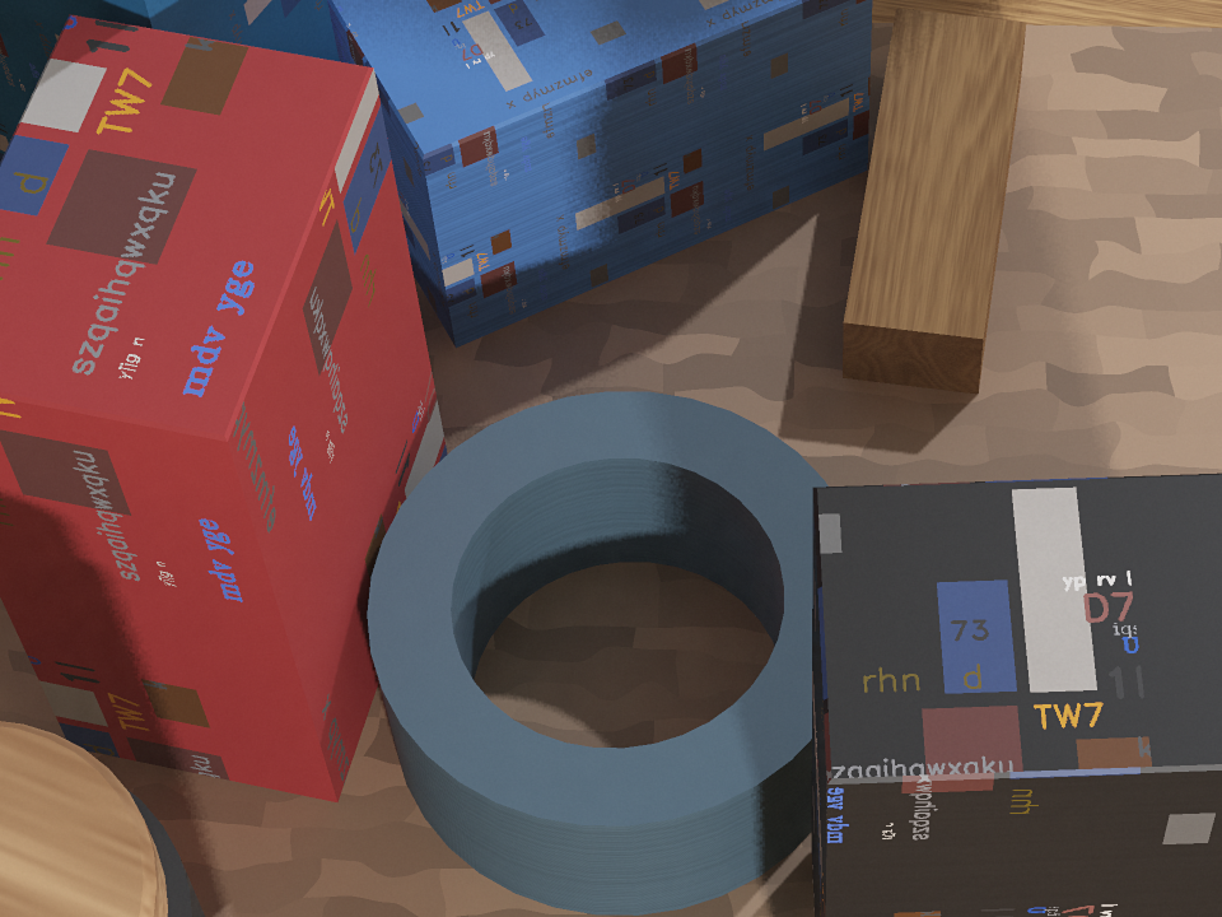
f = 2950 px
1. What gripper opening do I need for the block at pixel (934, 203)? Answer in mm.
36 mm
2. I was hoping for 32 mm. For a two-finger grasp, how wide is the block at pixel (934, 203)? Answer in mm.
36 mm
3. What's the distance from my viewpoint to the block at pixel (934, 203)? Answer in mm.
762 mm
